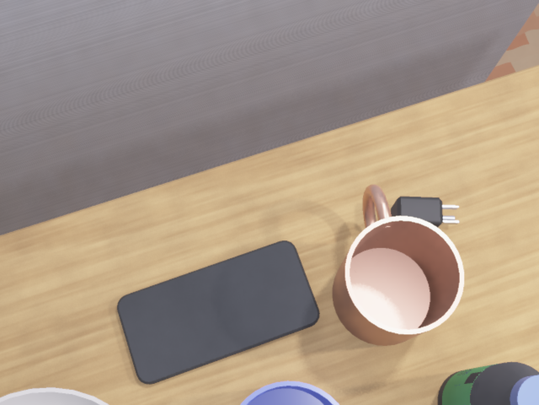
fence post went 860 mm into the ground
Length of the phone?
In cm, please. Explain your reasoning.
Depth ≈ 57.0 cm
Edge pixels: (127, 343), (308, 280)
Span in pixels = √((308 - 127)² + (343 - 280)²) = 192 px
Focal length ≈ 710 px
Real span = depth · span in pixels / focal length = 57.0 · 192 / 710 = 15.4 cm
